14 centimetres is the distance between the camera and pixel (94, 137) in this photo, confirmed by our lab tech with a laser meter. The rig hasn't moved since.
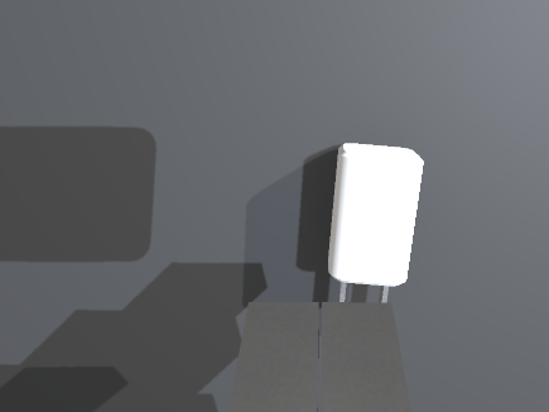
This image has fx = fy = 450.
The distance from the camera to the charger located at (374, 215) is 11 centimetres.
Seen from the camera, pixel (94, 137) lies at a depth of 14 centimetres.
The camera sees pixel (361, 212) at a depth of 12 centimetres.
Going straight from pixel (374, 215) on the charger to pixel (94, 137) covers 9 centimetres.
